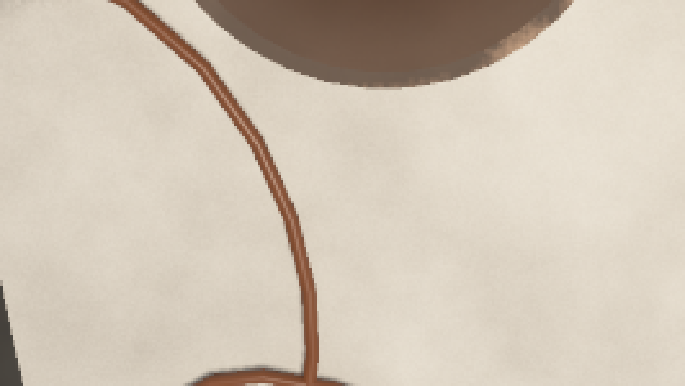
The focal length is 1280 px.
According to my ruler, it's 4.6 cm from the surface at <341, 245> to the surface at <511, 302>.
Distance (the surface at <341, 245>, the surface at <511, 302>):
4.6 cm
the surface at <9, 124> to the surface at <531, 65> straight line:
12.4 cm
